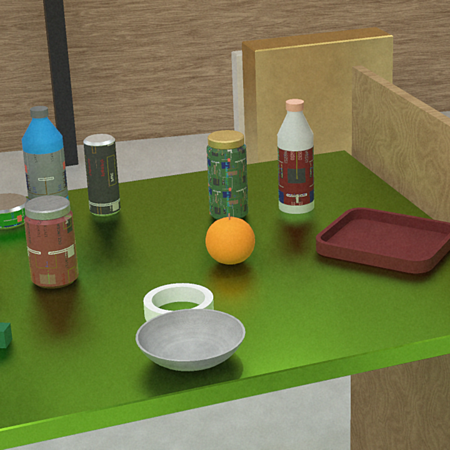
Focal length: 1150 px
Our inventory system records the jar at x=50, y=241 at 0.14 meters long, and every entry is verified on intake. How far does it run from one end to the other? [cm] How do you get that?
Actual size ≈ 14.0 cm, as given
So the length is 14.0 cm.
